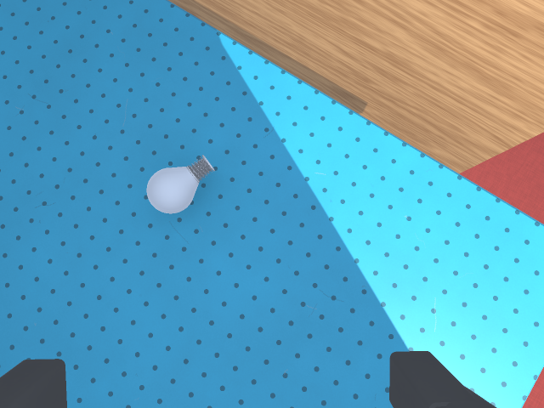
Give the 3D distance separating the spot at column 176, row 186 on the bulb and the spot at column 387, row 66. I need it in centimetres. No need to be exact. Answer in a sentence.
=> It's about 36 cm.
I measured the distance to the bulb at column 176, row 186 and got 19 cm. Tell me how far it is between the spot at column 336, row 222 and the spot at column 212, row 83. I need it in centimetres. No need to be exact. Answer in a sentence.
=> I get 12 cm.
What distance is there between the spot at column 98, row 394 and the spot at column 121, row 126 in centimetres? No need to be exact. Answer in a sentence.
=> It comes to 16 cm.
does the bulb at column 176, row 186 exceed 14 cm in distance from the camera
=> Yes.
